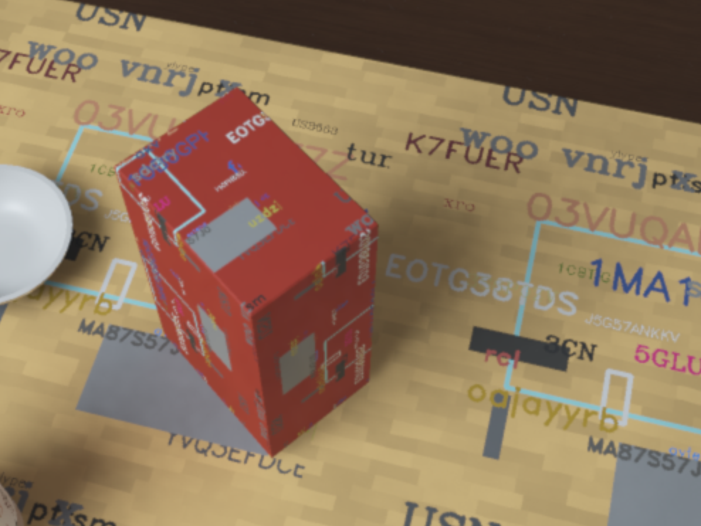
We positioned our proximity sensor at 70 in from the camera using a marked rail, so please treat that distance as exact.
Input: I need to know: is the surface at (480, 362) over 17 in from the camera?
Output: yes
